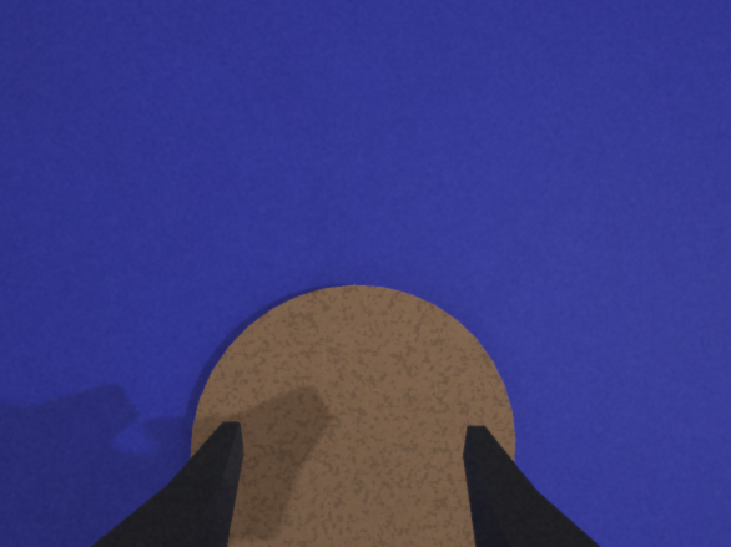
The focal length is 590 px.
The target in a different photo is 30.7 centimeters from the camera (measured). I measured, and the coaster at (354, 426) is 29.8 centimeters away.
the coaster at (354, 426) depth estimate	29.8 centimeters
